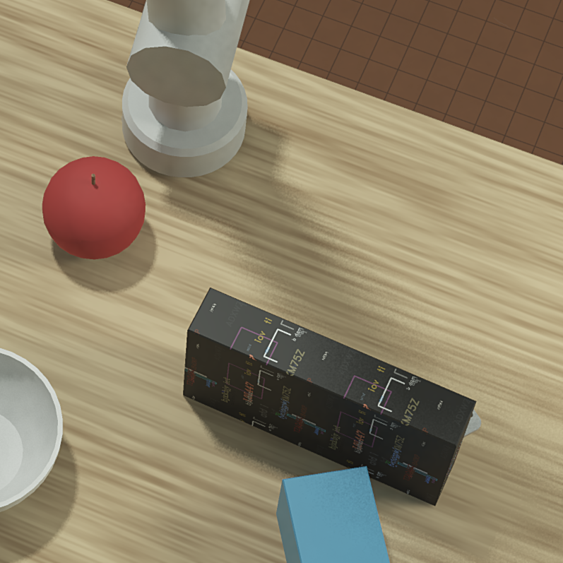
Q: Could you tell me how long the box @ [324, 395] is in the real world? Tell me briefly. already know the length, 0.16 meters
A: According to the information above, 0.16 meters.
